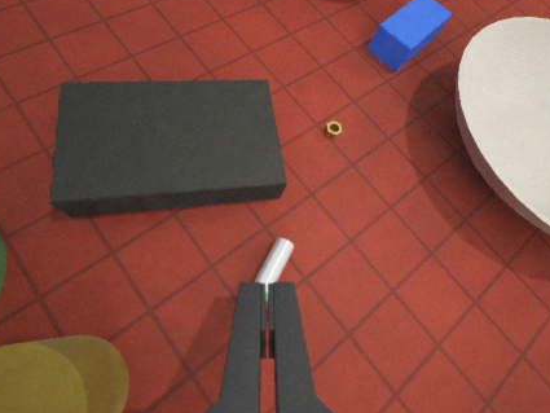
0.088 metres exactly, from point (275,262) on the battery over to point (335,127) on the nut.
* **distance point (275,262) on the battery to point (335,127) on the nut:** 0.088 metres
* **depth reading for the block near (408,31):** 0.182 metres
